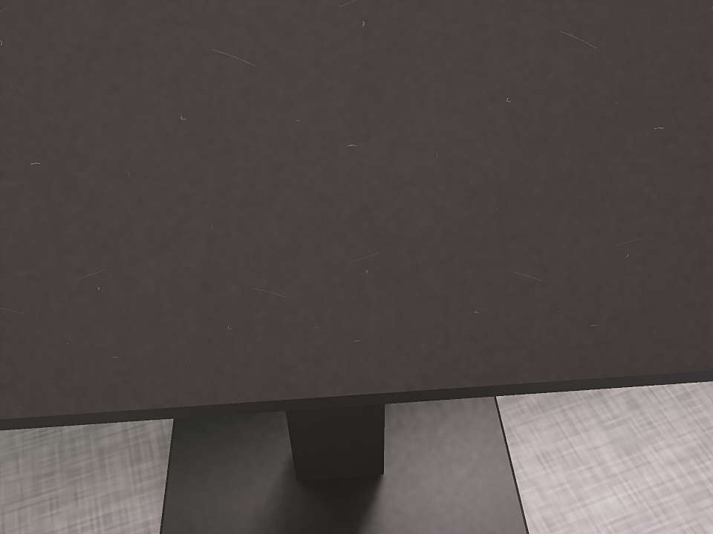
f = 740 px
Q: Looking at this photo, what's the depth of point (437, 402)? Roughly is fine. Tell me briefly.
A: Somewhere near 20 in.
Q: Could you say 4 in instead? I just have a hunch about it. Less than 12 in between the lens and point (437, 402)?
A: no
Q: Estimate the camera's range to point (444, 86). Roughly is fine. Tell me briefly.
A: Approximately 10 in.
